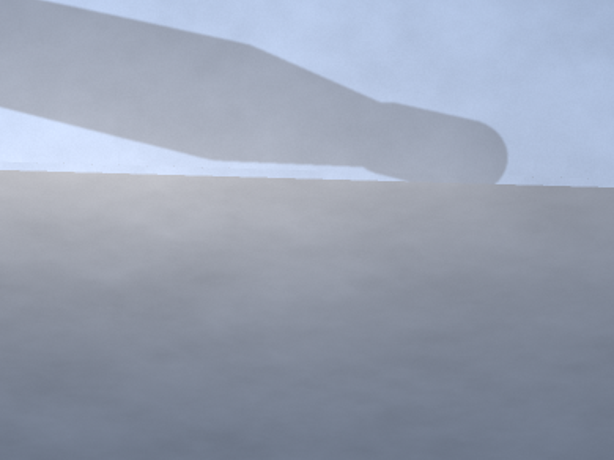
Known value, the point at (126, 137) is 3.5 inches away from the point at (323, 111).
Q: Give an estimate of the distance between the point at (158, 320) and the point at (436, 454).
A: 8.9 inches.
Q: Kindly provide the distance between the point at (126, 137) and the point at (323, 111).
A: 3.5 inches.
